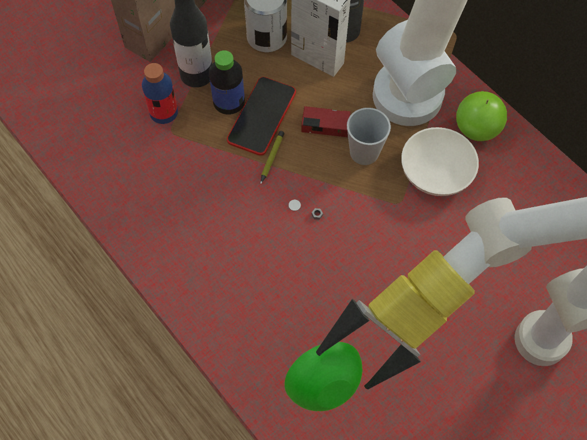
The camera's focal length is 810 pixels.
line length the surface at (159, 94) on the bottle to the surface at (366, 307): 0.55m
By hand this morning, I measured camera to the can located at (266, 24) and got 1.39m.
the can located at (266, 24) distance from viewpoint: 1.39m
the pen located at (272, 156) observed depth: 1.36m
